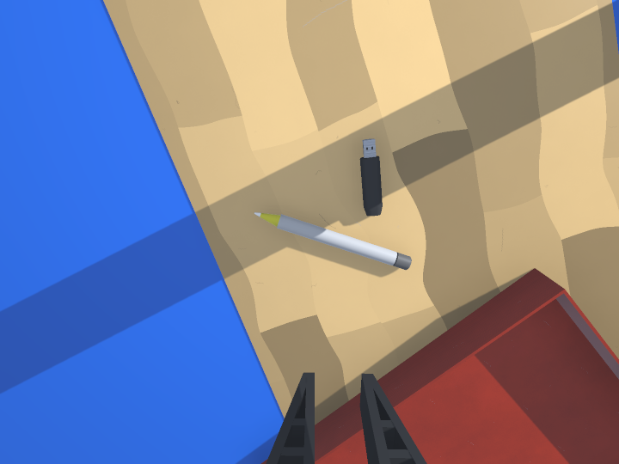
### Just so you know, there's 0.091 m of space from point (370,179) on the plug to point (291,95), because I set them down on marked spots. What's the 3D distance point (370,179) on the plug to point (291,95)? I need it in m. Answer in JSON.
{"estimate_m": 0.091}

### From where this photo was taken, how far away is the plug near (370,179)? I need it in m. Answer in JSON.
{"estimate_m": 0.325}

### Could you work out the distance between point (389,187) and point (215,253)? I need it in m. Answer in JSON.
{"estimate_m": 0.162}

